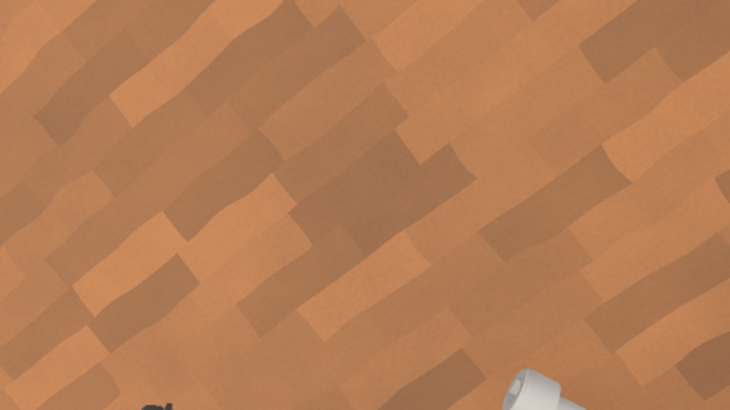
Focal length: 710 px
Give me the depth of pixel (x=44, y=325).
7.2 inches
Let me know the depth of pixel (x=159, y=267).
6.9 inches
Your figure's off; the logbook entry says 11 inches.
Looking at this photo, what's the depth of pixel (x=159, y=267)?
11 inches
